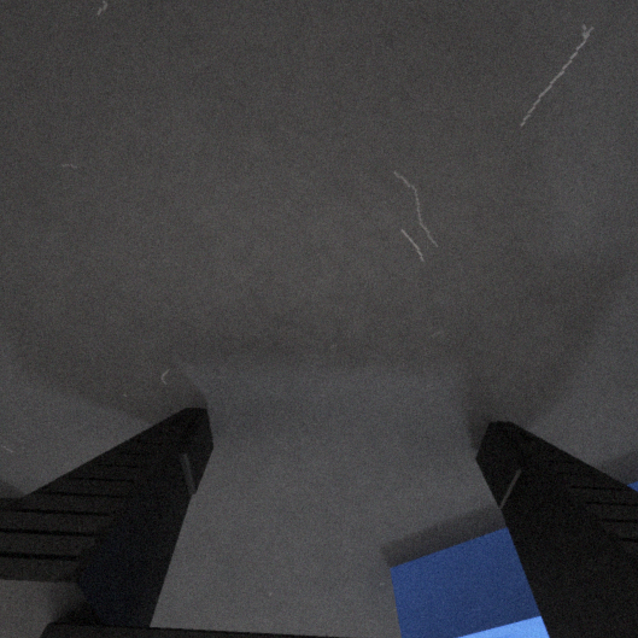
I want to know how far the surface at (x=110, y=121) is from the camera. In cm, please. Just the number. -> 6.8
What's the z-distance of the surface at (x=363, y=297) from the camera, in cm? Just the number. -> 8.5
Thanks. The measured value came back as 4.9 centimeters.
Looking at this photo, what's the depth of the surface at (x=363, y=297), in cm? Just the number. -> 4.9
